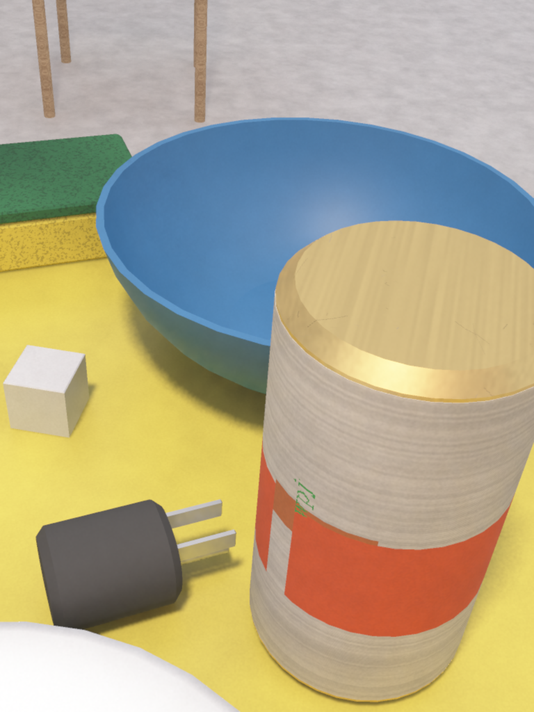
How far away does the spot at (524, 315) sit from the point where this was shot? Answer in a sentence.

It's about 7.2 inches away.

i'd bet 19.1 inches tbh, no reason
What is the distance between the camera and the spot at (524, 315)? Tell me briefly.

About 7.2 inches.

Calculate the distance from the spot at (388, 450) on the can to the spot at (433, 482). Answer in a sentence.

That's roughly 0.5 inches.

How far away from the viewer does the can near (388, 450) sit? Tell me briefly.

7 inches or so.

